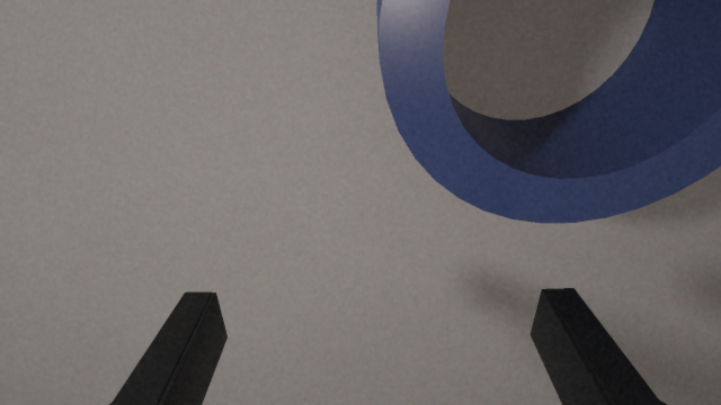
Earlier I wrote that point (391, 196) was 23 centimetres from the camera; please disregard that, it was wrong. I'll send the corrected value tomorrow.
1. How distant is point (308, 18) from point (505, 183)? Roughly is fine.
roughly 9 centimetres
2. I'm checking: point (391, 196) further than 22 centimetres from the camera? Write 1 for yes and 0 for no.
0
